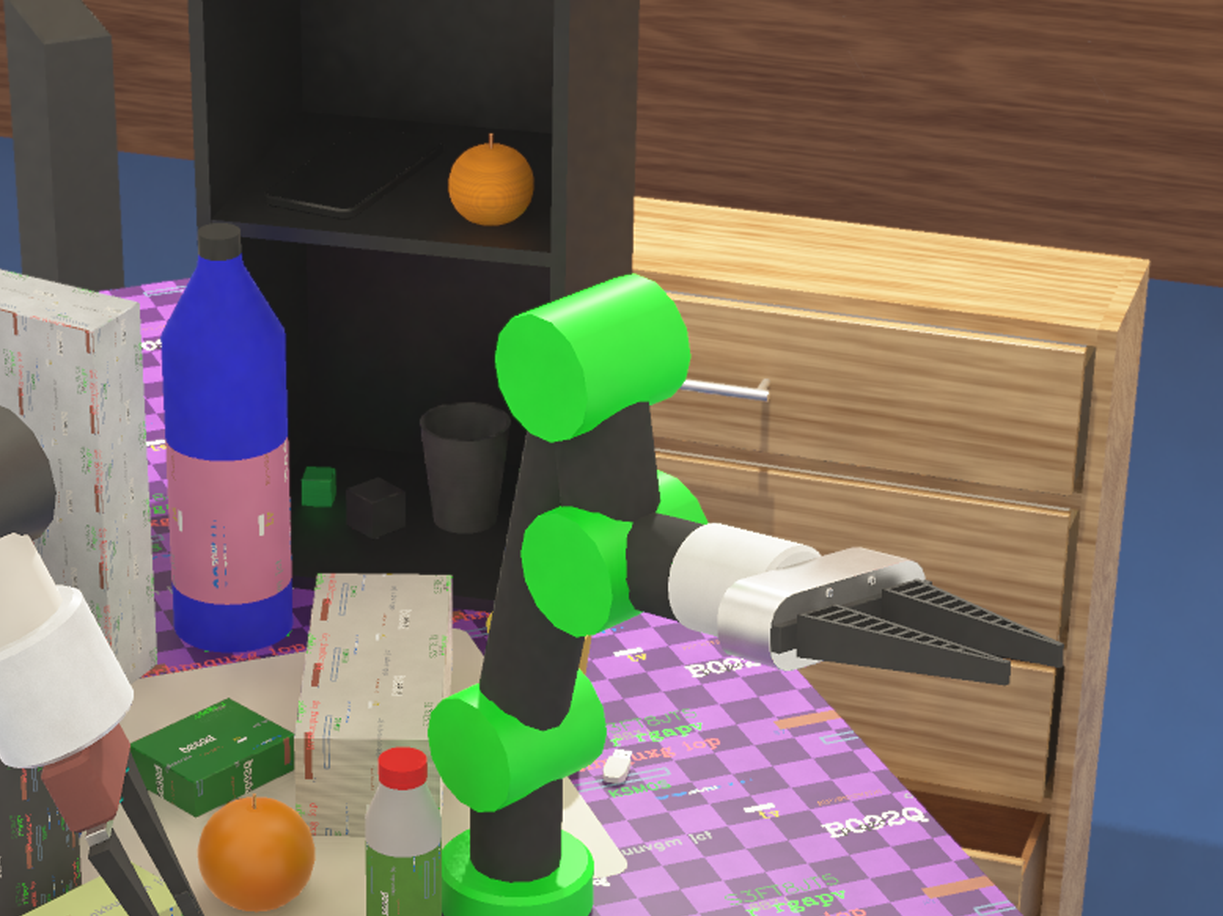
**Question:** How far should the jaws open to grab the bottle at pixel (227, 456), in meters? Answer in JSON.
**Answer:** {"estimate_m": 0.09}

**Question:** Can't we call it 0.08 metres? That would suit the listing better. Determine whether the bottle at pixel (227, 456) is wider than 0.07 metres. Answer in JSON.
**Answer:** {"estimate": true}

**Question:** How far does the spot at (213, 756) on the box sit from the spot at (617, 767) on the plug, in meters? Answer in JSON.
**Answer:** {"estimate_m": 0.28}

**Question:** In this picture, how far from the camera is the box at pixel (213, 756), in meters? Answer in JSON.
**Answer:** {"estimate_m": 2.4}

